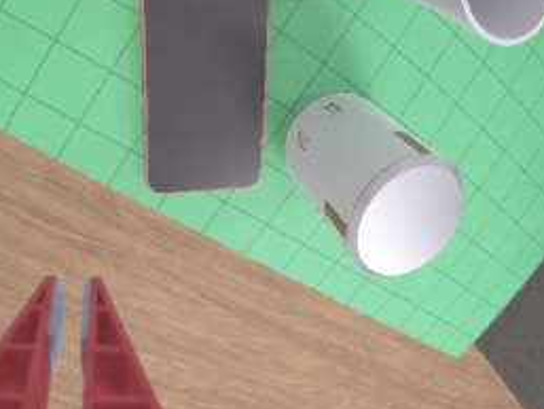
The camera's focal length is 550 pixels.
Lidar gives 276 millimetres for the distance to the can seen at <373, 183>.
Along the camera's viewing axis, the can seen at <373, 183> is 276 millimetres out.
